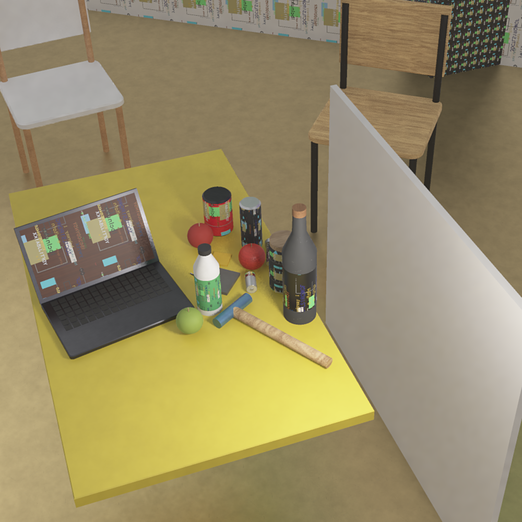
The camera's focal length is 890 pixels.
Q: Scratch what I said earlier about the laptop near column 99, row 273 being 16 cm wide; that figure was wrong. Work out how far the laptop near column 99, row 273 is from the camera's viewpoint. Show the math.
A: Real size ≈ 30.3 cm
Edge pixels: (37, 296), (155, 249)
Size in the image = √((155 - 37)² + (296 - 249)²) = 127 px
Depth = focal length · real size / size in the image = 890 · 30.3 / 127 = 212.3 cm
